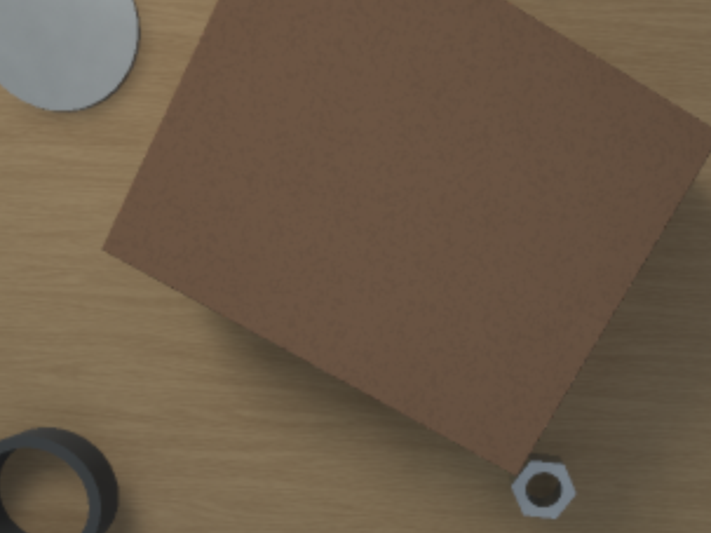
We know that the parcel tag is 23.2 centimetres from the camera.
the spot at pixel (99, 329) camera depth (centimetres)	49.1
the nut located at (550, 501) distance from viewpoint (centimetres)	42.8
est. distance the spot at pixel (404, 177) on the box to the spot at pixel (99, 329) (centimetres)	24.9
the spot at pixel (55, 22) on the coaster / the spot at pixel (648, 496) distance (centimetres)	49.5
